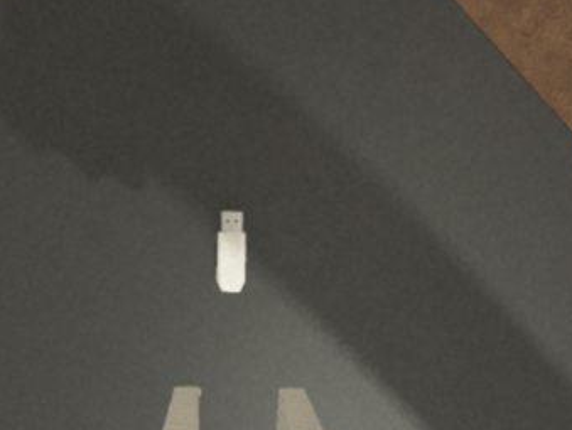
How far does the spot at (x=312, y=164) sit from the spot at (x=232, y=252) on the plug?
7.1 centimeters.
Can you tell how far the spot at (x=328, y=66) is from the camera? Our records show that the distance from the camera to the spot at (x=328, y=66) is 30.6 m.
30.6 m can't be right. It looks like about 30.6 centimeters.
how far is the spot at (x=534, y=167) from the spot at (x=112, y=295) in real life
26 centimeters.
